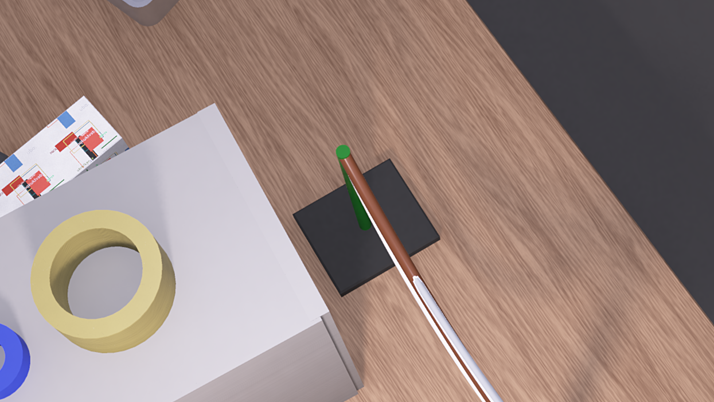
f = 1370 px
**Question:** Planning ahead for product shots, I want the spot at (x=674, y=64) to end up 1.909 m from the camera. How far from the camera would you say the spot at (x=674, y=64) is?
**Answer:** That's 1.596 m.

